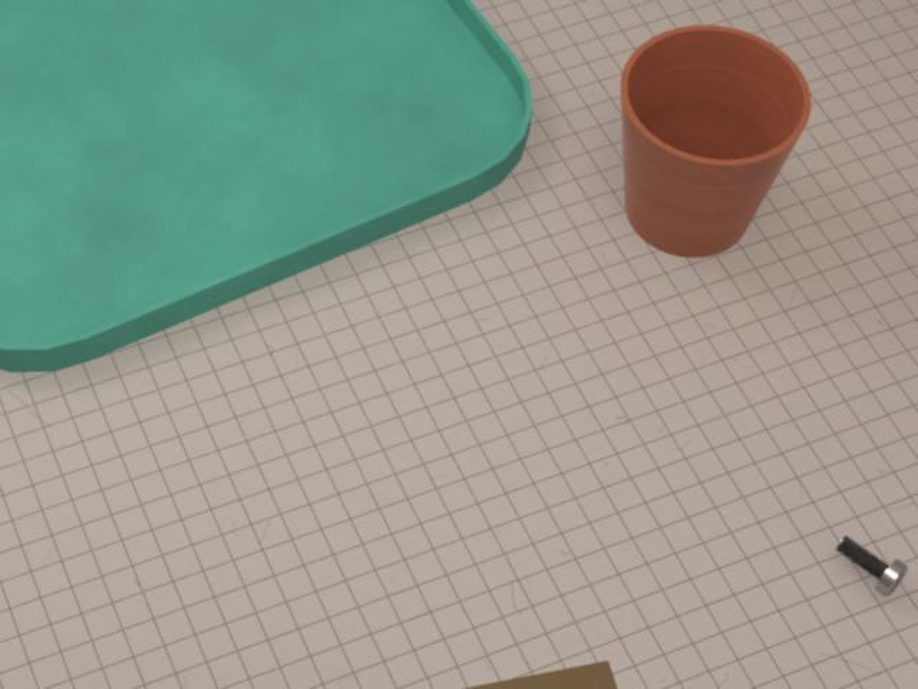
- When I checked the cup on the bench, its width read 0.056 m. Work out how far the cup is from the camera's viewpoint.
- 0.669 m
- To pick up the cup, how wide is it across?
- 0.056 m
